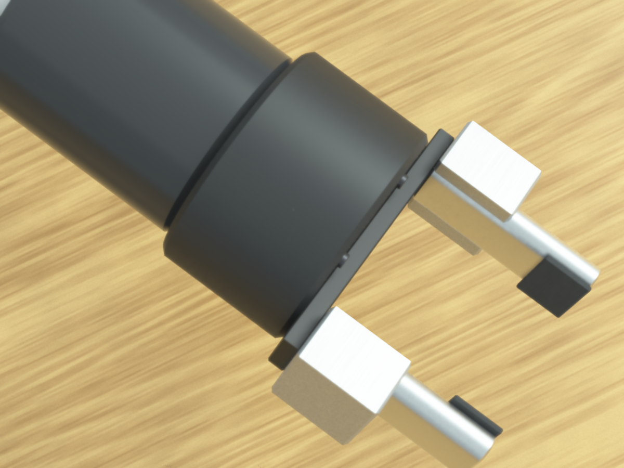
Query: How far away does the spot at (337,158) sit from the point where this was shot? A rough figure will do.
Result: 42 cm
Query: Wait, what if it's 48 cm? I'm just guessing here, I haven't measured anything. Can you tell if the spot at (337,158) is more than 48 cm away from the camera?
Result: nope
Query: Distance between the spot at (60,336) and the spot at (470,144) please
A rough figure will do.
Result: 28 cm
